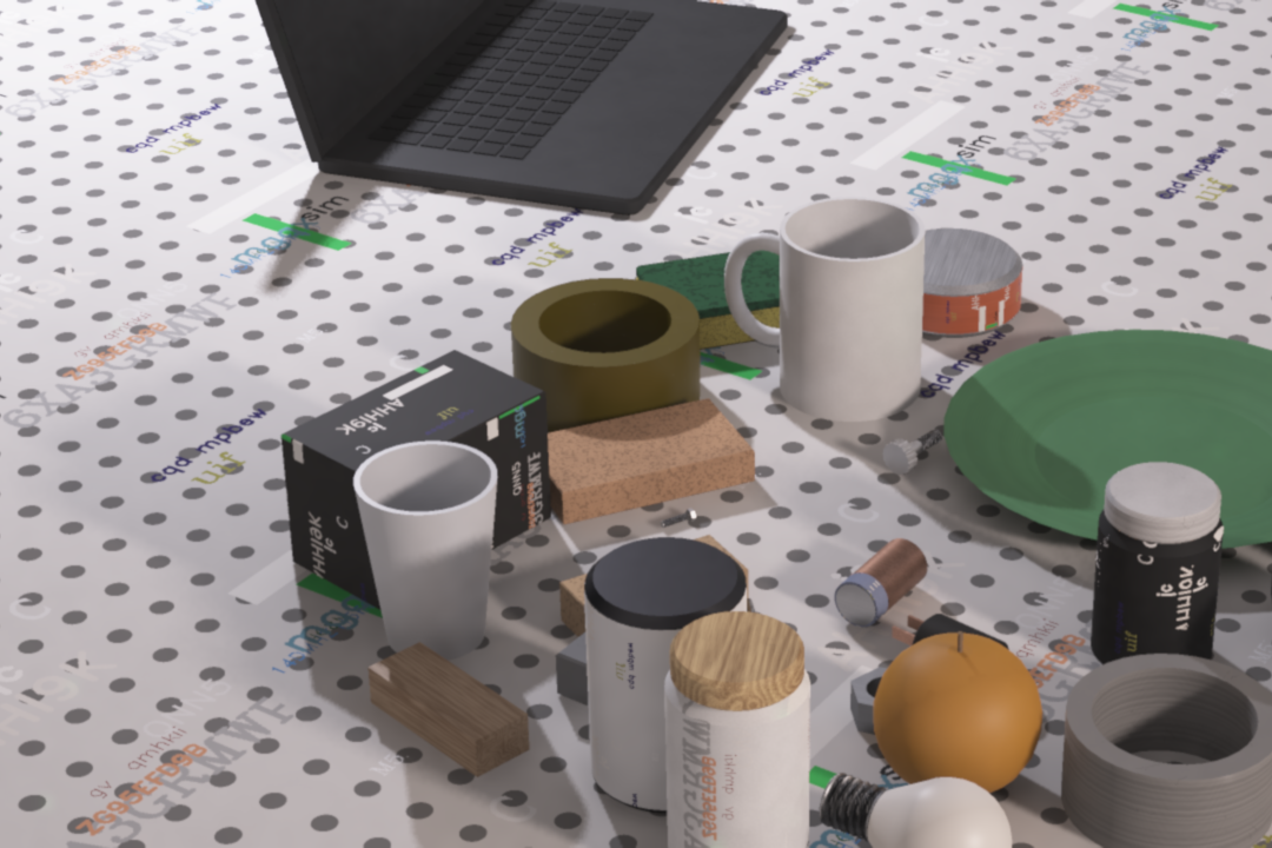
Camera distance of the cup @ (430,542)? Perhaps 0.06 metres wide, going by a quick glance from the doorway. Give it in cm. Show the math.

Actual size ≈ 6.1 cm
Endpoints: (367, 544), (490, 554)
Apparent size = √((490 - 367)² + (554 - 544)²) = 123 px
Focal length ≈ 2990 px
Depth = focal length × actual size / apparent size = 2990 × 6.1 / 123 = 148.3 cm
